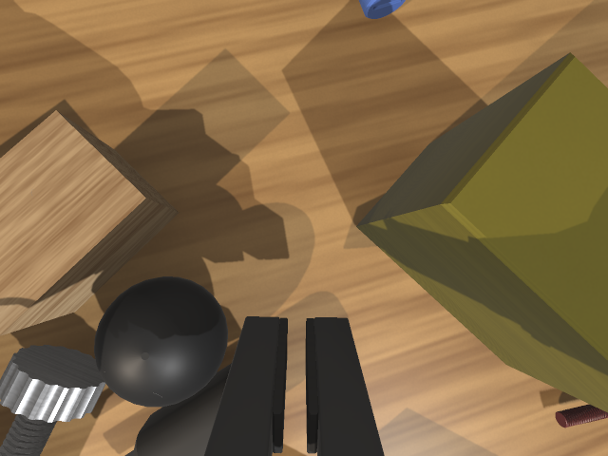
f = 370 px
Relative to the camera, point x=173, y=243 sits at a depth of 140 millimeters.
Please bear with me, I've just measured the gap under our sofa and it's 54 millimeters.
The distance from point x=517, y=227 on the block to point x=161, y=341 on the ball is 92 millimeters.
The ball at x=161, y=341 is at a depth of 100 millimeters.
